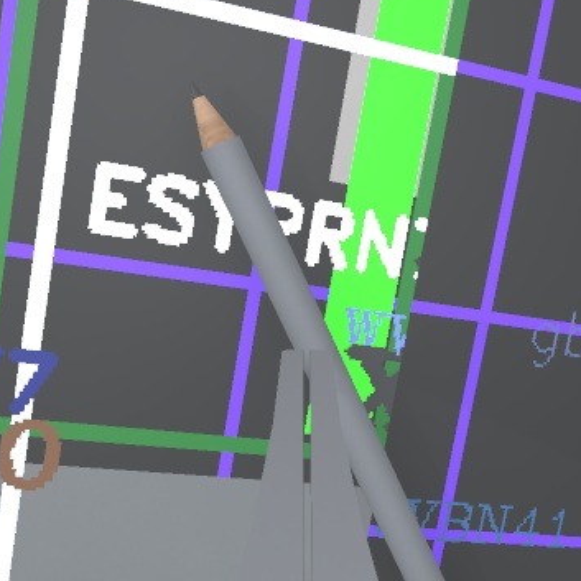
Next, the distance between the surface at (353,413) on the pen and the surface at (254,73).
6.6 cm
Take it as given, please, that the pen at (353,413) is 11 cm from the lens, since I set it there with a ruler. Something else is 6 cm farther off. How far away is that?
17 cm
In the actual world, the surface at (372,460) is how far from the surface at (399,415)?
1.2 cm
